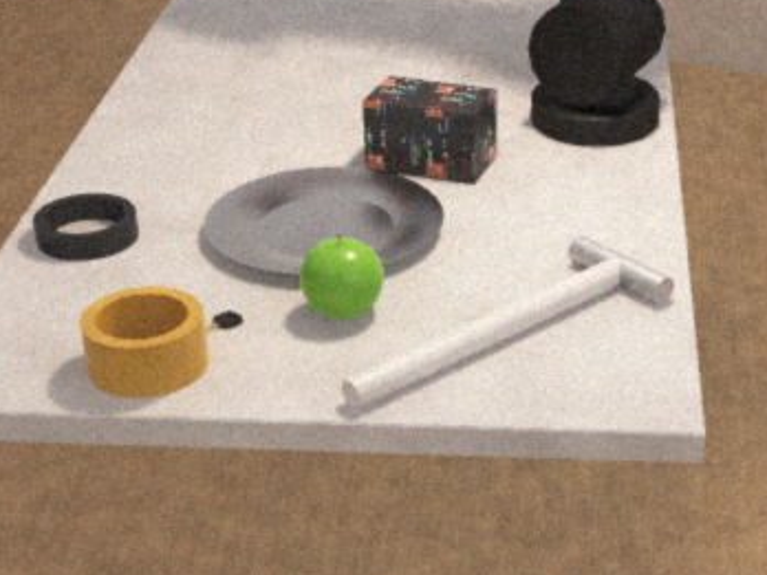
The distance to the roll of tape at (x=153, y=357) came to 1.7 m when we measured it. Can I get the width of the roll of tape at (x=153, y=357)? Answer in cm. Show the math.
Depth ≈ 170.0 cm (given)
Edges: (84, 352), (203, 332)
Apparent size = sqrt((203 - 84)^2 + (352 - 332)^2) = 121 px
Focal length ≈ 1550 px
Actual size = depth * apparent size / focal length = 170.0 * 121 / 1550 = 13.3 cm
